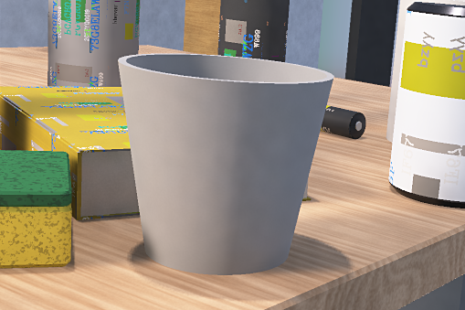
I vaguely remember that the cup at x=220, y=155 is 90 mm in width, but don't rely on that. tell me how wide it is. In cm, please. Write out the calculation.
Distance: about 34.0 cm
Opposite edges: (132, 157), (308, 173)
Apparent span = sqrt((308 - 132)^2 + (173 - 157)^2) = 177 px
Focal length: about 840 px
Actual span = distance * apparent span / focal length = 34.0 * 177 / 840 = 7.2 cm
